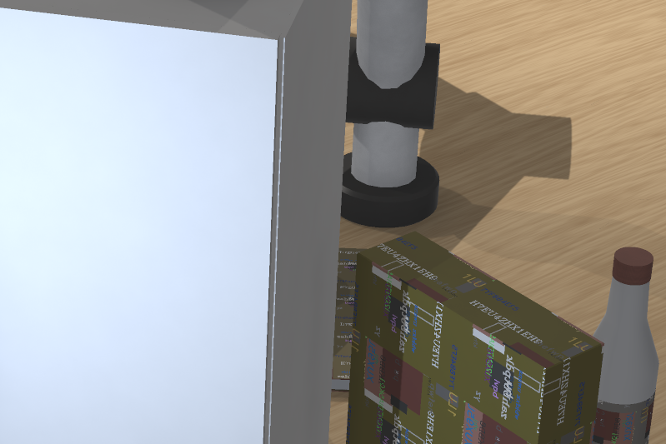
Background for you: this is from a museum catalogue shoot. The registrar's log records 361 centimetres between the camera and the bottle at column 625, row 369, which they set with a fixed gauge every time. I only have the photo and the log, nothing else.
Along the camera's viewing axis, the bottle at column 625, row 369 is 361 centimetres out.
